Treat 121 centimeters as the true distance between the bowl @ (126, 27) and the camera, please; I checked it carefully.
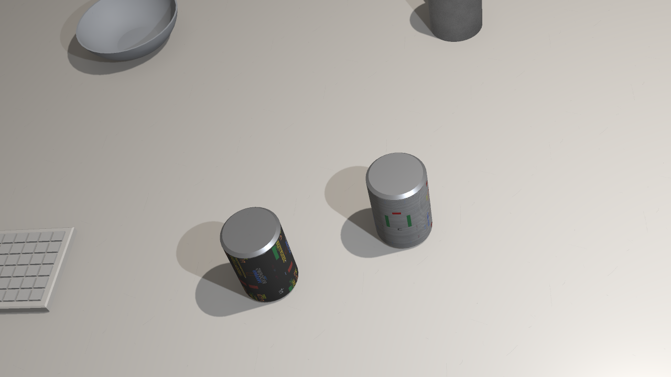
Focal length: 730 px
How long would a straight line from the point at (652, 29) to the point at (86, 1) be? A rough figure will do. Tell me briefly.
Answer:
I get 93 centimeters.
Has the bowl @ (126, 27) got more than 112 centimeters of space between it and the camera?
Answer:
yes
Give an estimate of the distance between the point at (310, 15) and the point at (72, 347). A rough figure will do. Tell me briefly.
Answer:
I get 61 centimeters.
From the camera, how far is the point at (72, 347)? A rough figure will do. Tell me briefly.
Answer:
The camera is 85 centimeters from the point at (72, 347).
